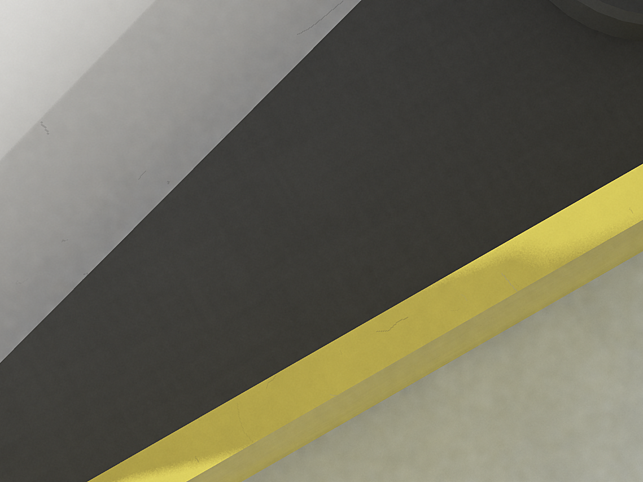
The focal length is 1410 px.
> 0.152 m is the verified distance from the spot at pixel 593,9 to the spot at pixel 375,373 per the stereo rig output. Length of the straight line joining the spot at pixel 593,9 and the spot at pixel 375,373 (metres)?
0.152
